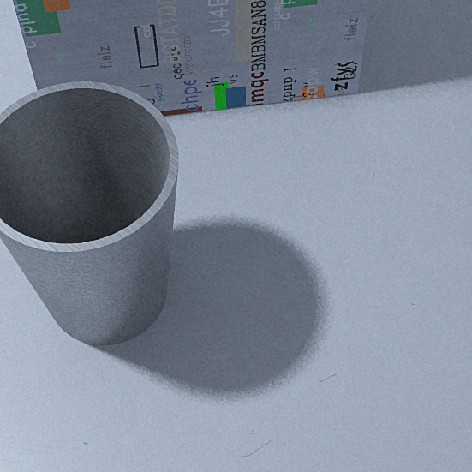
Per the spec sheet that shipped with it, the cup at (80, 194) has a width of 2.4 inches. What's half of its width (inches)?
1.2 inches.
